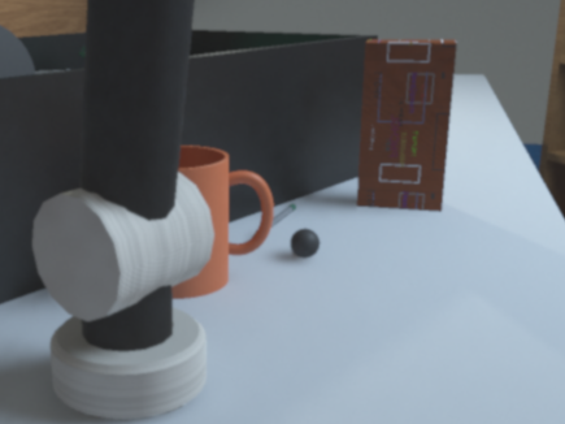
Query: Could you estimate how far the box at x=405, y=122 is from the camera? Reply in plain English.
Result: The depth is 783 mm.
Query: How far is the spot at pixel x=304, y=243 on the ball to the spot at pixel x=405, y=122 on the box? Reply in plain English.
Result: The distance is about 214 mm.
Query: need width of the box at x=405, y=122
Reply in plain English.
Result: Just about 87 mm.
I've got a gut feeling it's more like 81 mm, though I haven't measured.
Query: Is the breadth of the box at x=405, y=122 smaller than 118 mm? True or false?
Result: True
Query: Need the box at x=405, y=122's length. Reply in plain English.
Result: About 177 mm, I think.
